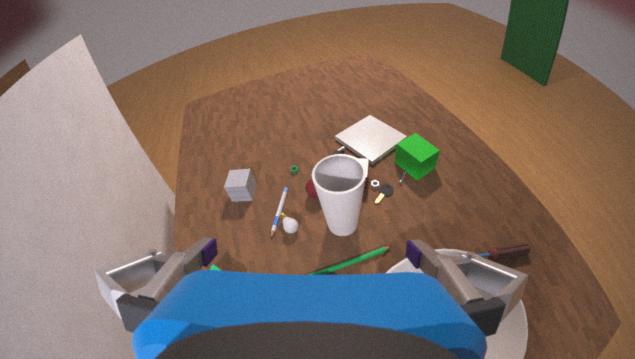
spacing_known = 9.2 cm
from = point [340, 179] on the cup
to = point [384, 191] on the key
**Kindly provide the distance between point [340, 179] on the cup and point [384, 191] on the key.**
9.2 cm

